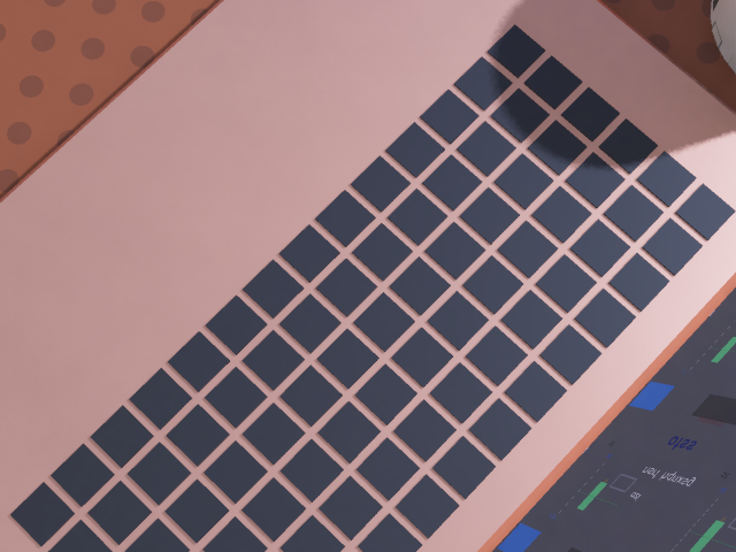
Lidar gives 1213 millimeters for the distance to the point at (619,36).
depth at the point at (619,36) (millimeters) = 1213
